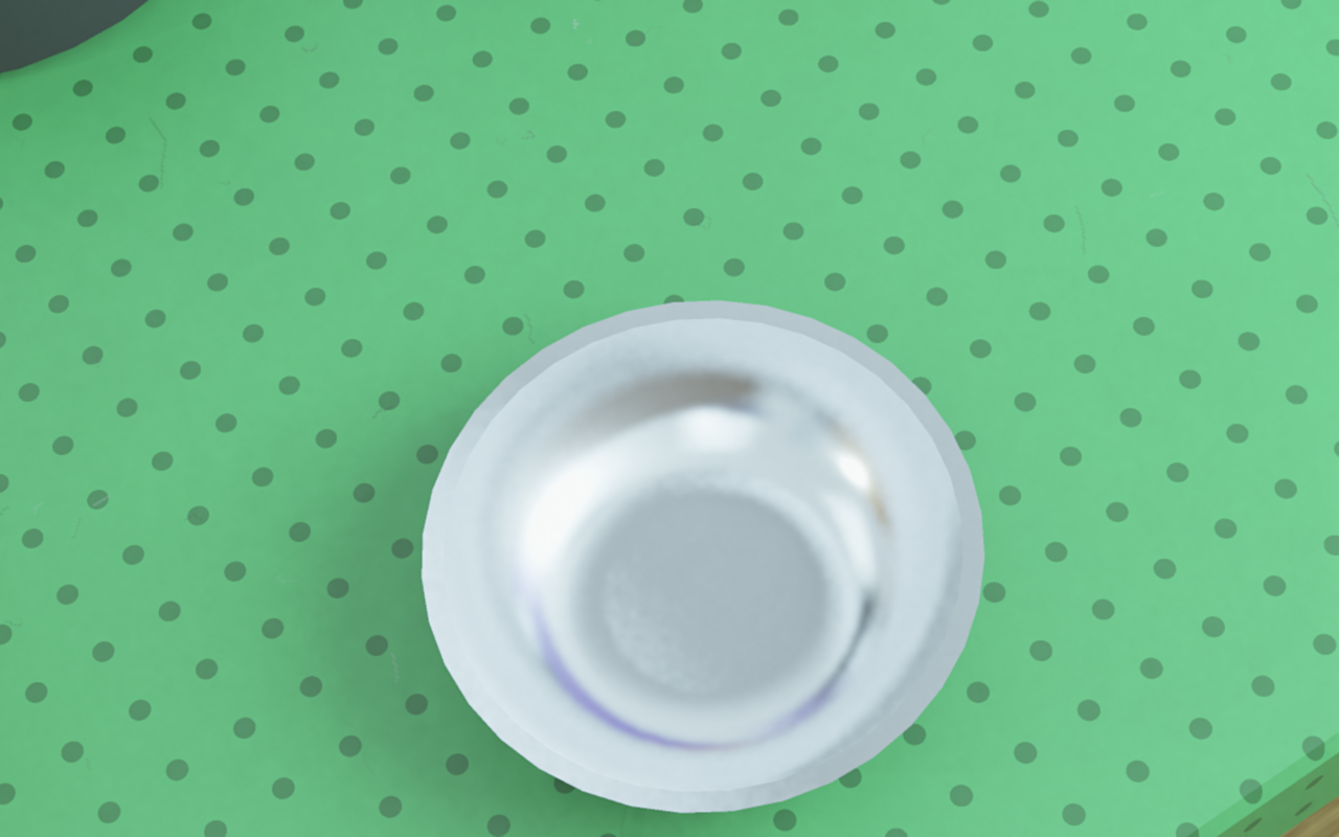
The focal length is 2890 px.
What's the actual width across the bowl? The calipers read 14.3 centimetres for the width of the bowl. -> 14.3 centimetres
